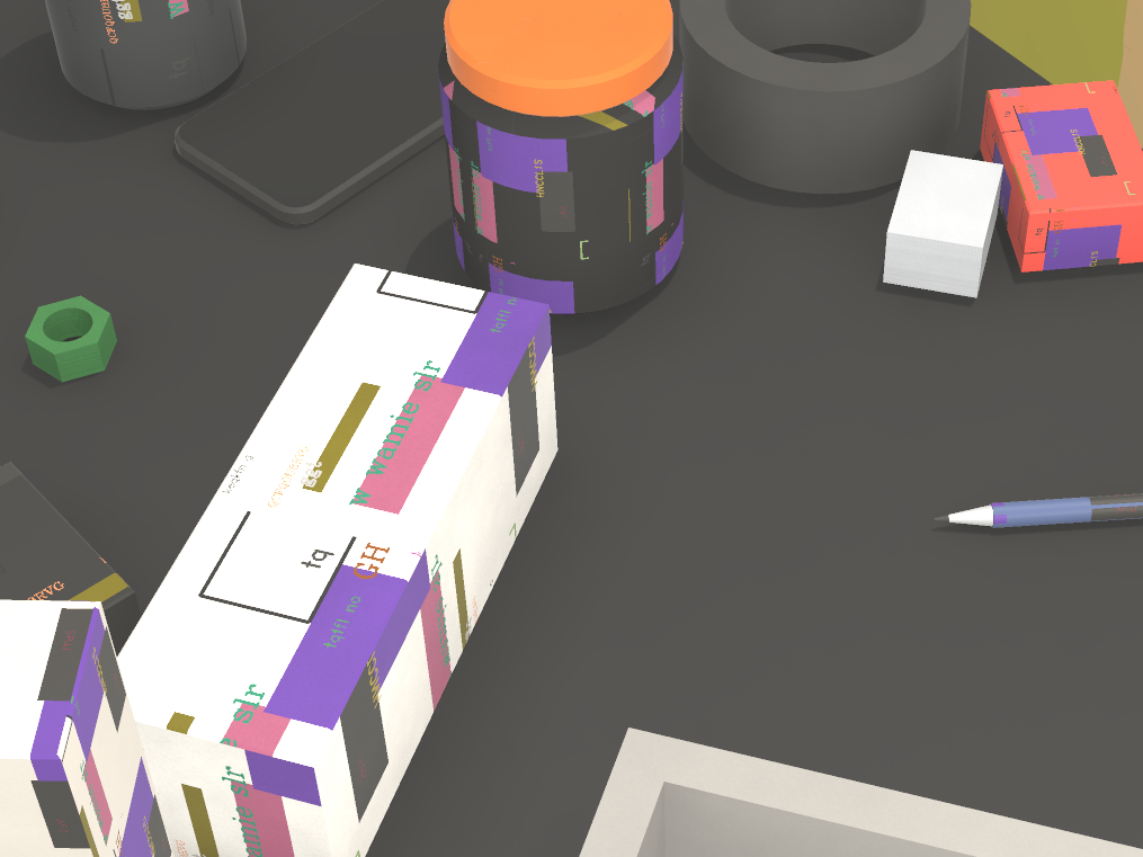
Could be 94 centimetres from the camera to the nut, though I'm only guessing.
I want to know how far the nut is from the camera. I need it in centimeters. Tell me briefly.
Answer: The distance between the lens and the nut is 81.2 centimetres.
